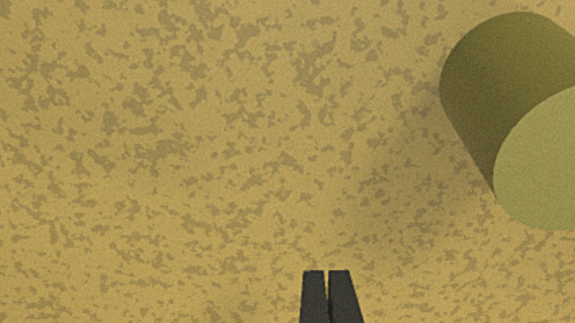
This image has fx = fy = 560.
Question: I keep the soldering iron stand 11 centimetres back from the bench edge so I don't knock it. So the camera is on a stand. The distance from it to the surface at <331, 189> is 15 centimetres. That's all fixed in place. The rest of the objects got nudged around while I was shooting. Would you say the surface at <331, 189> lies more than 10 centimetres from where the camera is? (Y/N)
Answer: Y

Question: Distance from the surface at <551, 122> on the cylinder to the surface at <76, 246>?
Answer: 12 centimetres

